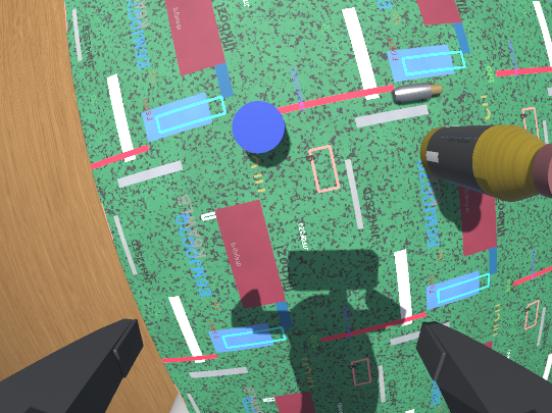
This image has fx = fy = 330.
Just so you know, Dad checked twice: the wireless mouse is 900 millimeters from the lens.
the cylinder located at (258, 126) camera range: 243 millimeters.
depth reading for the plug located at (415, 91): 255 millimeters.
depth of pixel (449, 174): 231 millimeters.
